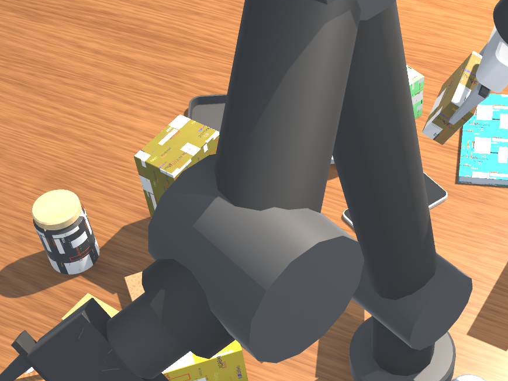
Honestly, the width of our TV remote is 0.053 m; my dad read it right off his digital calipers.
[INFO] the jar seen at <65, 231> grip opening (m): 0.07
